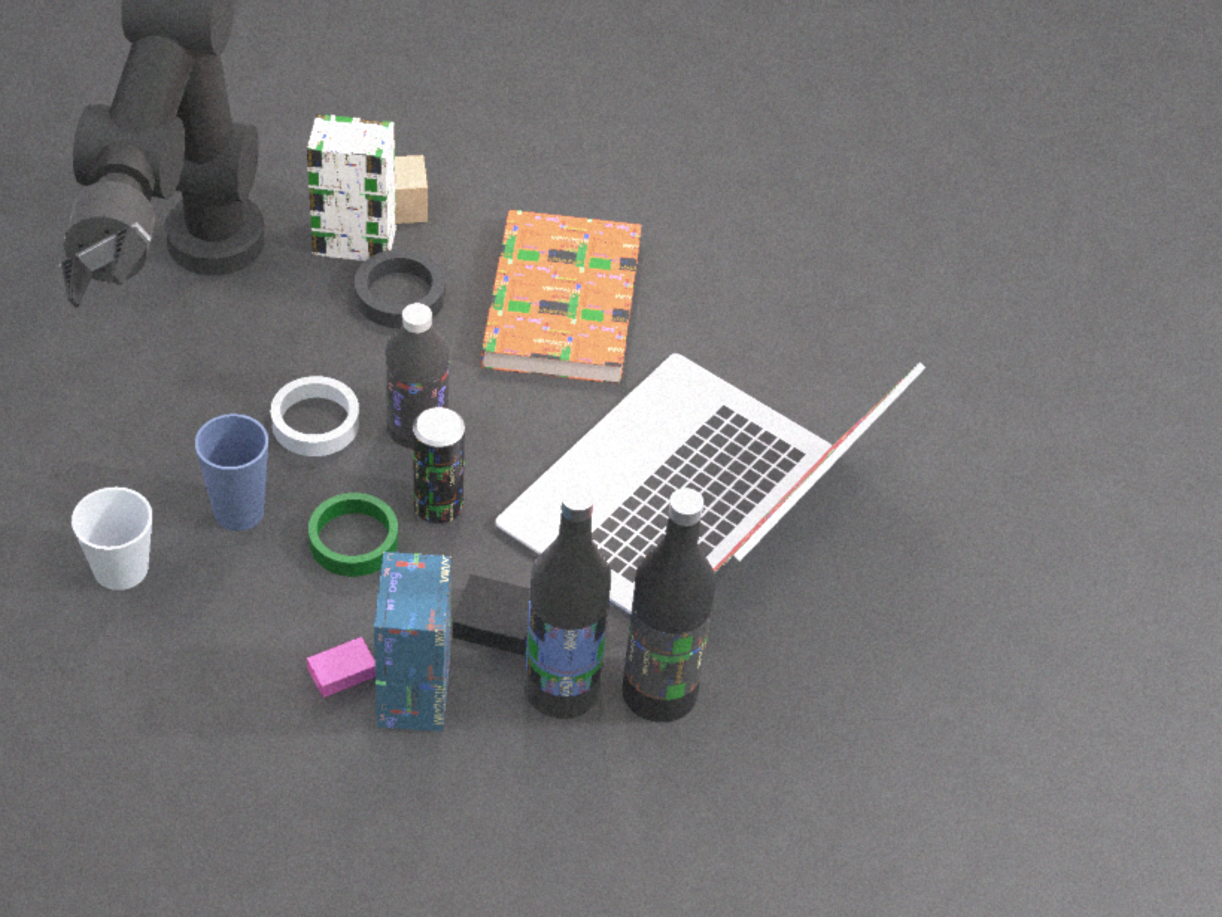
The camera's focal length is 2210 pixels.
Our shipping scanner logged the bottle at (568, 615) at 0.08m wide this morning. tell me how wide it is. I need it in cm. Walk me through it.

Actual size ≈ 8.0 cm (given)
Answer: 8.0 cm
